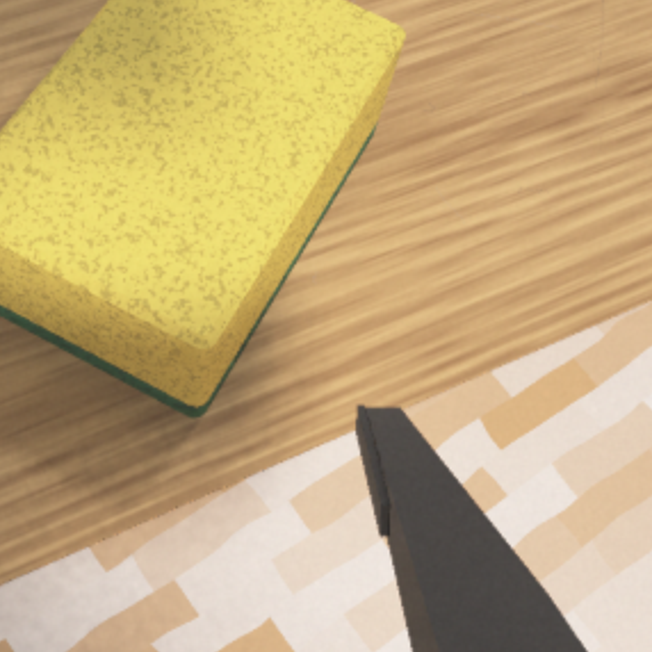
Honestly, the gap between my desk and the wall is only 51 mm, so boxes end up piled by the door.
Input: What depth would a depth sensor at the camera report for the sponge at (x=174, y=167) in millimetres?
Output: 219 mm.
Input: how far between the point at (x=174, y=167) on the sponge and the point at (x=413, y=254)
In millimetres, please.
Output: About 74 mm apart.
